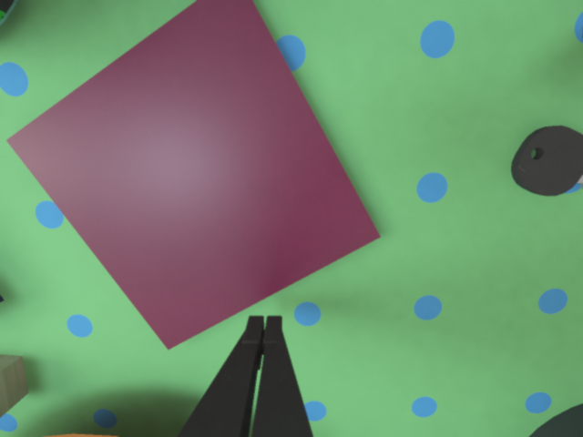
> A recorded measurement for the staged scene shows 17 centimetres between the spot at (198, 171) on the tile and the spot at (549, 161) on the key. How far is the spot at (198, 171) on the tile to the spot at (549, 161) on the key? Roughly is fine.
17 centimetres
